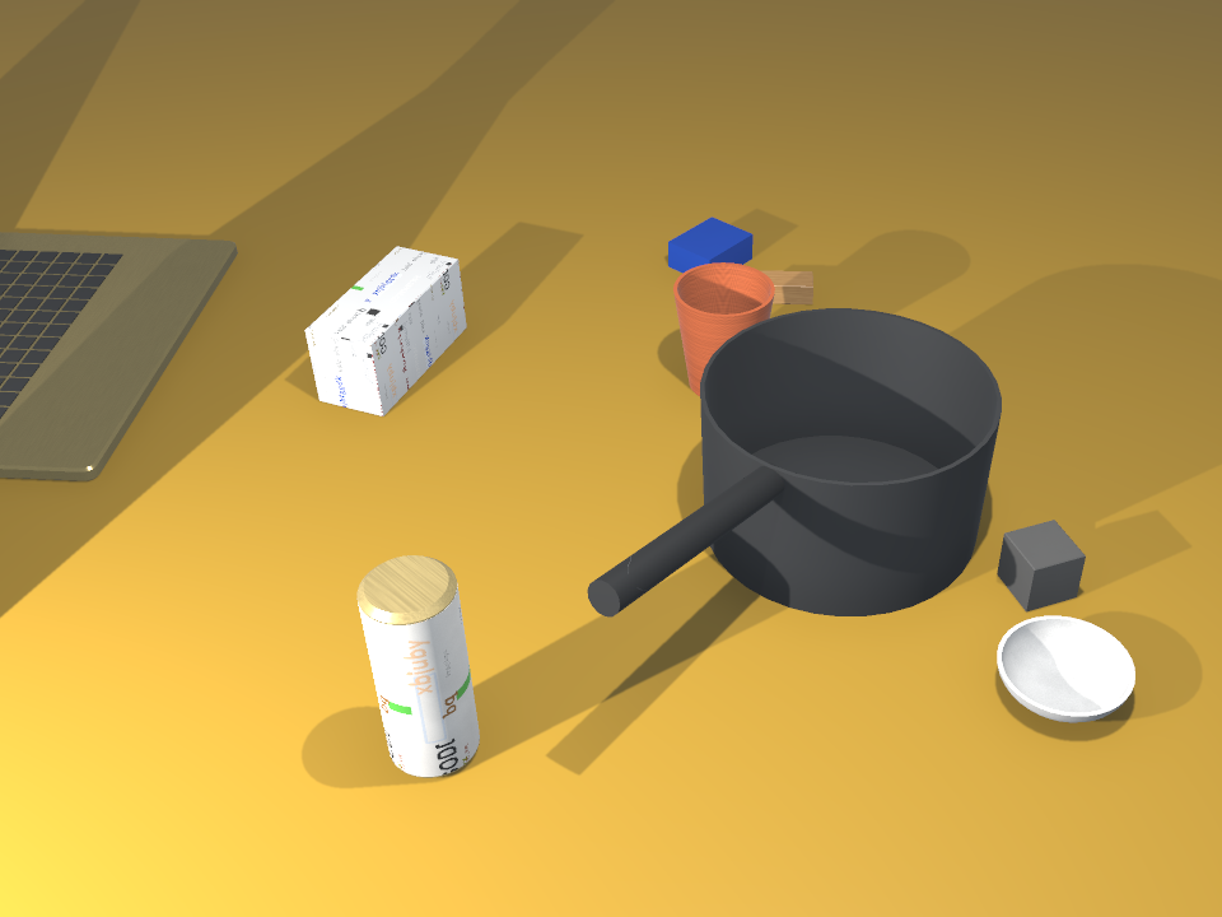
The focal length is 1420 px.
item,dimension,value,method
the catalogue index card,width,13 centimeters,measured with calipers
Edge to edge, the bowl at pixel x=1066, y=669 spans 8 centimeters.
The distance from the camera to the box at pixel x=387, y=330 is 108 centimeters.
